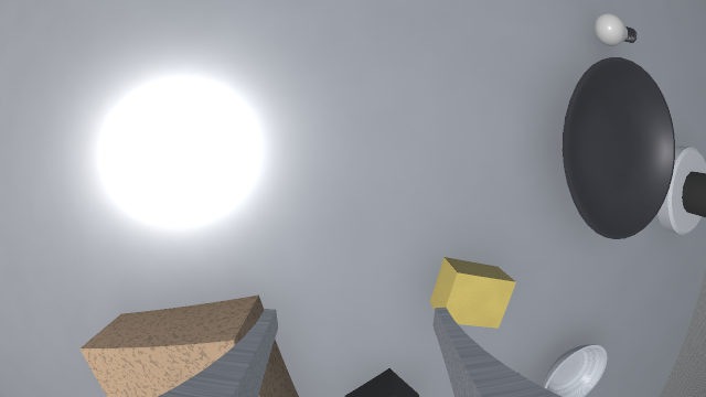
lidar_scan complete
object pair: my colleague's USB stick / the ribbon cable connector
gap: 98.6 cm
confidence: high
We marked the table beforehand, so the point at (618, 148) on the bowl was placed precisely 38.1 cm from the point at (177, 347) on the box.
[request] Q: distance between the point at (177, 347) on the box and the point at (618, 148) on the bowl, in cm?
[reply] 38.1 cm
